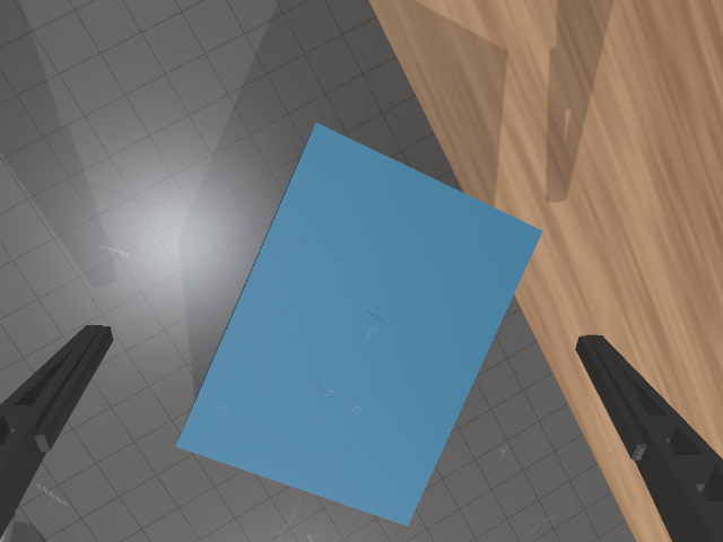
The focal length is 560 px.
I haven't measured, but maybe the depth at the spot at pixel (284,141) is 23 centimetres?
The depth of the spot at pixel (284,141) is 14 centimetres.
